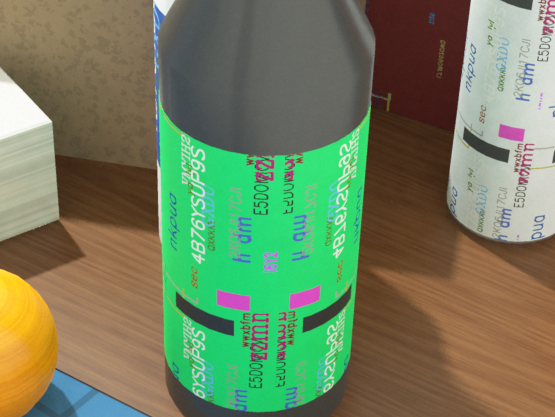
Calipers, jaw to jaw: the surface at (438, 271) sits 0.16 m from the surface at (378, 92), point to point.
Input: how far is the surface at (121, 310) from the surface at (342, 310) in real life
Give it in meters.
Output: 0.15
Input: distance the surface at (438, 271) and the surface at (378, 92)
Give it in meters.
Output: 0.16
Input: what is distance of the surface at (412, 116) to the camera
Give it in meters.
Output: 0.98
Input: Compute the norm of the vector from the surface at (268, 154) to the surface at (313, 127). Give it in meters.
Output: 0.02
